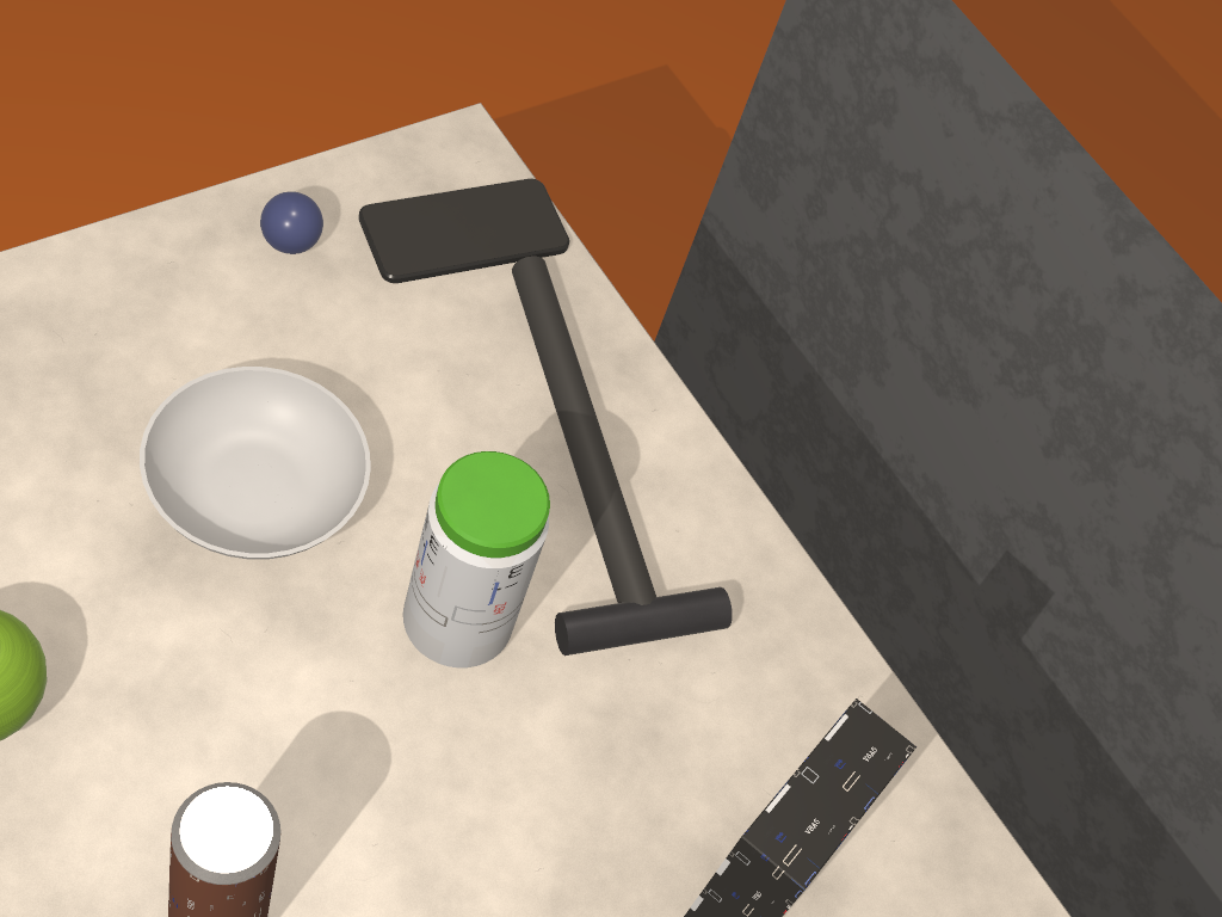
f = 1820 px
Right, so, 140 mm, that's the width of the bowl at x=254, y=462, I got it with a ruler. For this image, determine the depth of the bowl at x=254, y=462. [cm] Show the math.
Real size ~ 14.0 cm (as stated)
Edges: (140, 462), (369, 462)
Size in pixels = 369 - 140 = 229 px
Depth = focal length * real size / size in pixels = 1820 * 14.0 / 229 = 111.3 cm
